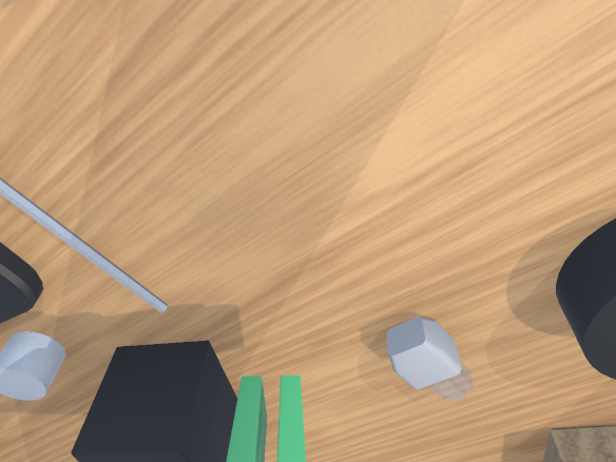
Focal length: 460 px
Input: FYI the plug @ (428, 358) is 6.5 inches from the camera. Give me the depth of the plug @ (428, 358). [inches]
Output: 6.5 inches
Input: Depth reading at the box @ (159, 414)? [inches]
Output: 6.6 inches
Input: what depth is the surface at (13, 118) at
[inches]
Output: 5.1 inches
